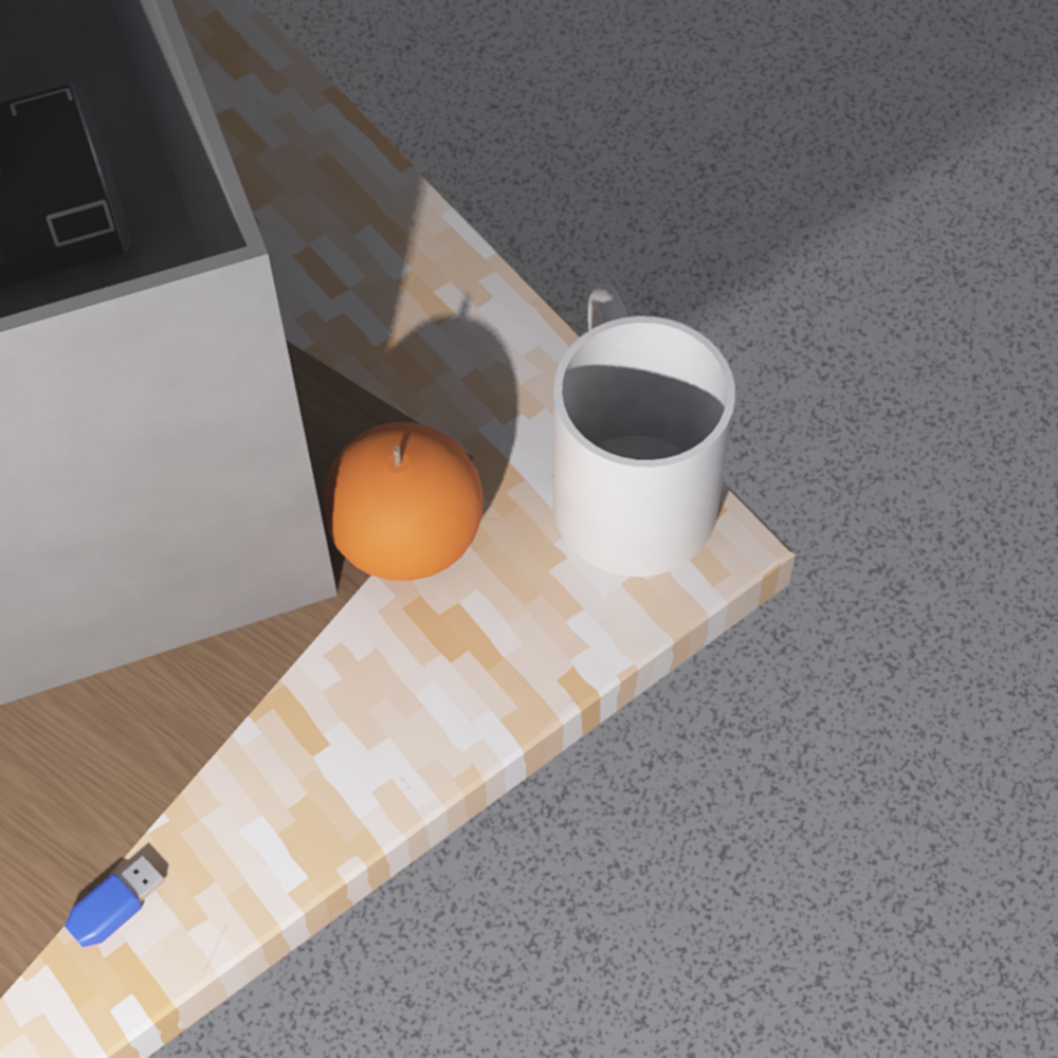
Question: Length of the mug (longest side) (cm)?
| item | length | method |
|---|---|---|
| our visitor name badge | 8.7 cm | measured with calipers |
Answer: 10.5 cm.

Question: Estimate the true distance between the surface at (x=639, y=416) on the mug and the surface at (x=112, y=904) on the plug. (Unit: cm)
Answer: 28.2 cm.

